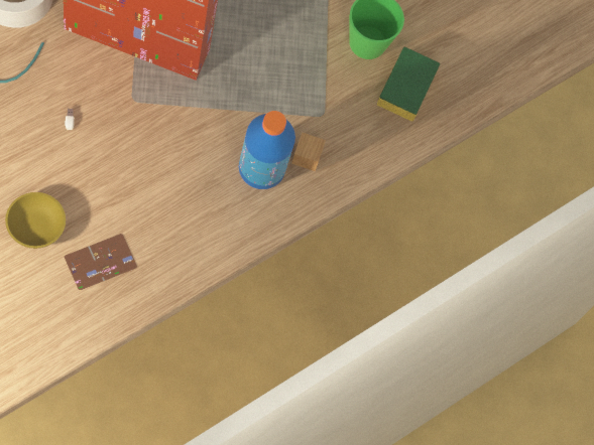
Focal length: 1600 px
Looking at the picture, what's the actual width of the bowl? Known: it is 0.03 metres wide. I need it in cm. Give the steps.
True size = 3.0 cm, as given
No estimate is needed, so the answer is 3.0 cm.
